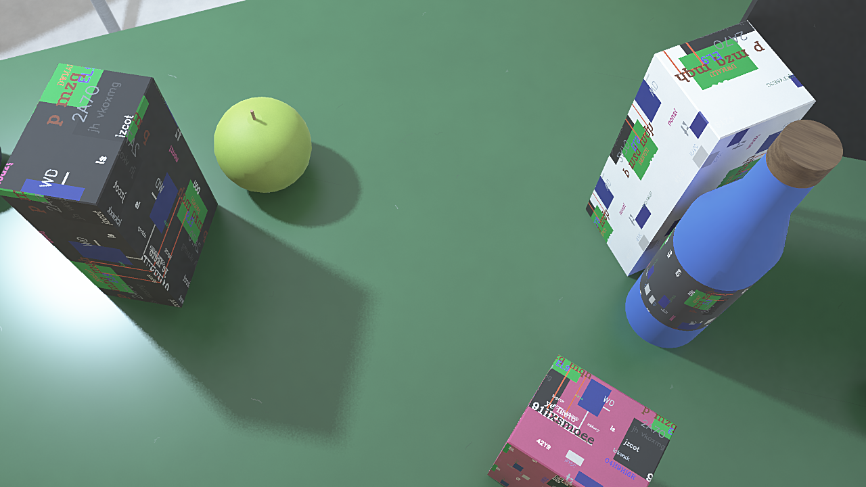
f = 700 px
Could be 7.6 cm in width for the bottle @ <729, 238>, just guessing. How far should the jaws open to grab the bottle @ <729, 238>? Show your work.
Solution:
Depth ≈ 41.9 cm
Edges: (701, 195), (768, 269)
Span in pixels = sqrt((768 - 701)^2 + (269 - 195)^2) = 100 px
Real span = depth * span in pixels / focal length = 41.9 * 100 / 700 = 6.0 cm
